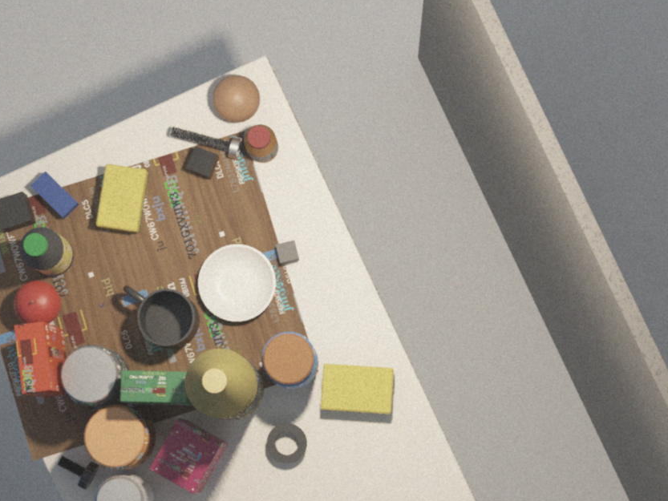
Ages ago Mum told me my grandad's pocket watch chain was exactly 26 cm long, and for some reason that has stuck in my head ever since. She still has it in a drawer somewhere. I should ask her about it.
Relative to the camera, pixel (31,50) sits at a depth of 360 cm.
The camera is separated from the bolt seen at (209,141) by 291 cm.
